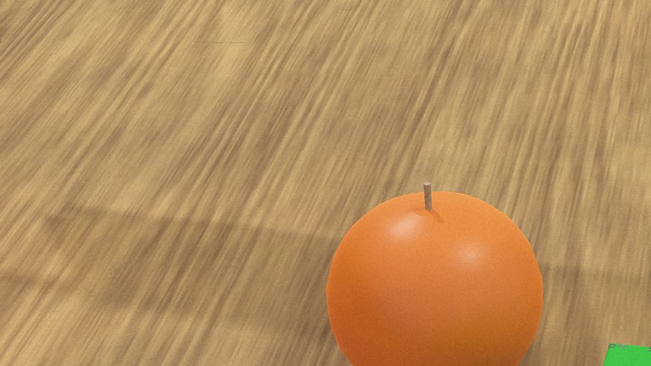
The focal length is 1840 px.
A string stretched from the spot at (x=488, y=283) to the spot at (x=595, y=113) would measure 0.255 meters.
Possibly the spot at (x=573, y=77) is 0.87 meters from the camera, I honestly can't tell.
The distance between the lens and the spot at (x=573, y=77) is 0.911 meters.
